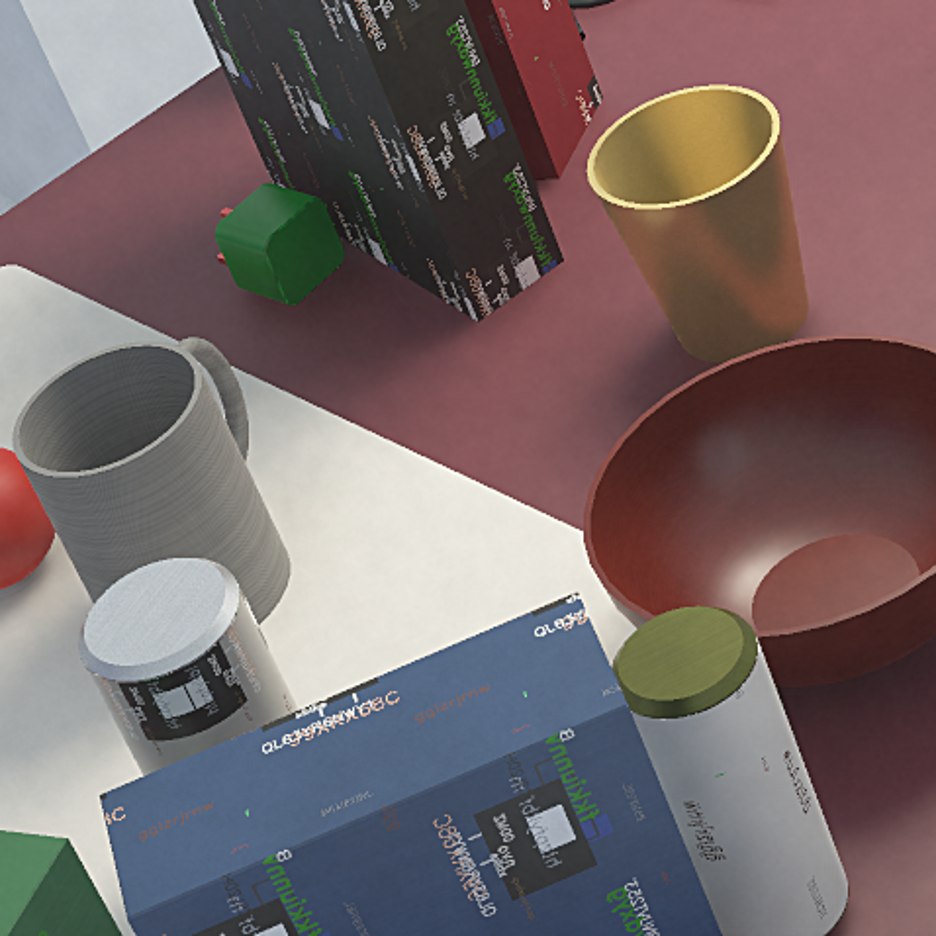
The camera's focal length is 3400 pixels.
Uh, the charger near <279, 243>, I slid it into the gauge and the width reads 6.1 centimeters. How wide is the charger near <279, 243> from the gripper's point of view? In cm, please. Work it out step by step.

True span = 6.1 cm (given)
So the width is 6.1 cm.
